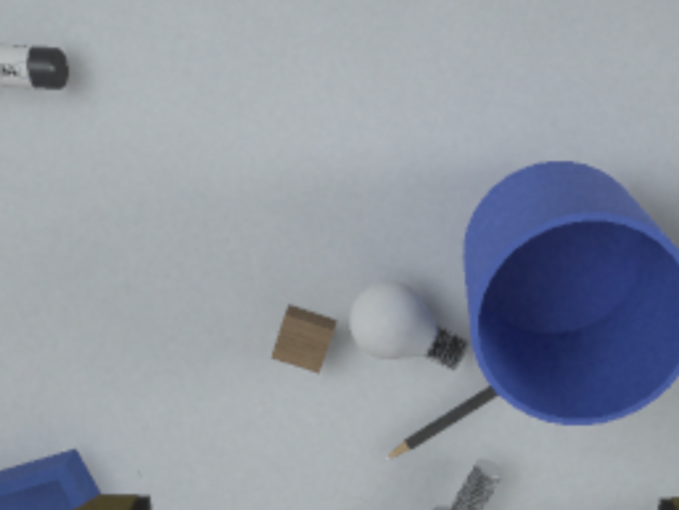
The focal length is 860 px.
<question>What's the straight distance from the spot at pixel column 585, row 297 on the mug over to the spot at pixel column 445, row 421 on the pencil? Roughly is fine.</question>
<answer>About 9 cm</answer>
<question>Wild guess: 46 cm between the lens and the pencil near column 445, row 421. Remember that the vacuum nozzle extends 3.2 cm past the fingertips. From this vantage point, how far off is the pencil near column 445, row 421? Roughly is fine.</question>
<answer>About 43 cm</answer>
